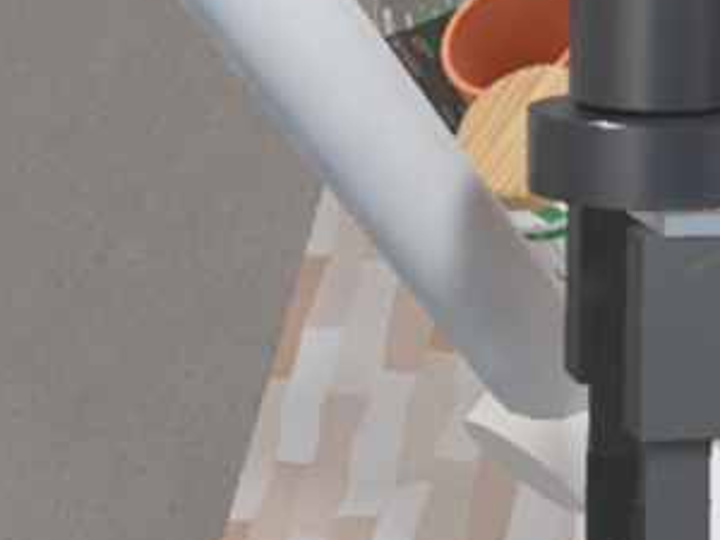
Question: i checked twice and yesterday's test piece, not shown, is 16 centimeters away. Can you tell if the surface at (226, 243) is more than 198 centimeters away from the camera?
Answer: Yes

